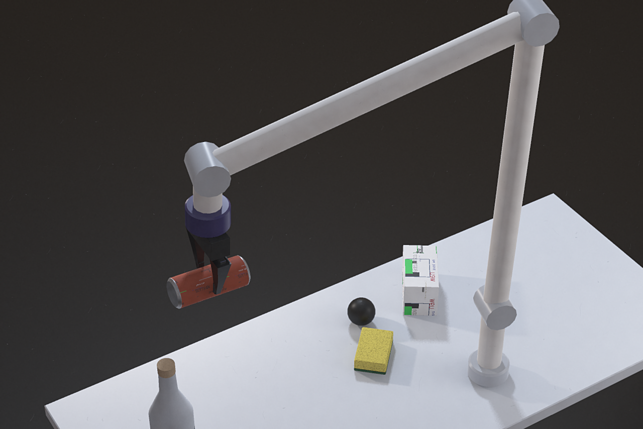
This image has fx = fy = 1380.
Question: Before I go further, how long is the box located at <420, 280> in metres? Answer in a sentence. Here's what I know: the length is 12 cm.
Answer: The longest visible dimension of the box located at <420, 280> is 0.12 m.

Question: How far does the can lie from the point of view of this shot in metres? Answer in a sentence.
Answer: The camera is separated from the can by 1.88 m.

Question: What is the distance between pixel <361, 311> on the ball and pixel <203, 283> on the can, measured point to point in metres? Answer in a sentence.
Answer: In the real scene, pixel <361, 311> on the ball and pixel <203, 283> on the can are separated by 0.44 m, point to point.

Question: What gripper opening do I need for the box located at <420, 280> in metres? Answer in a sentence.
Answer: The width of the box located at <420, 280> is 0.06 m.

